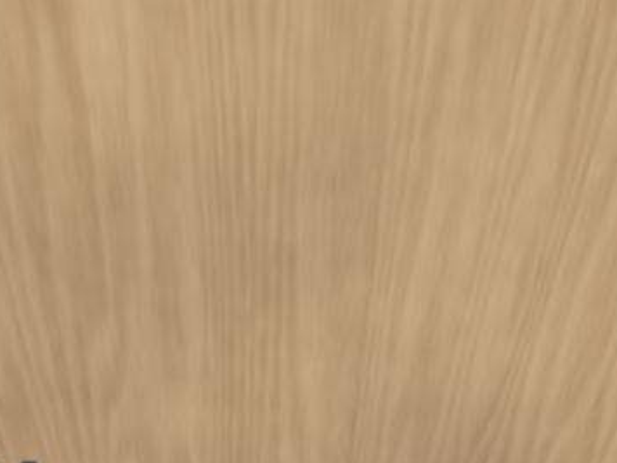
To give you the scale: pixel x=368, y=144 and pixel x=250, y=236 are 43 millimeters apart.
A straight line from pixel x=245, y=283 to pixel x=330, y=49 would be 77 millimeters long.
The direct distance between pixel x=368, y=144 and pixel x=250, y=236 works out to 43 millimeters.
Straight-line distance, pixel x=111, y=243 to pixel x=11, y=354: 58 millimeters.
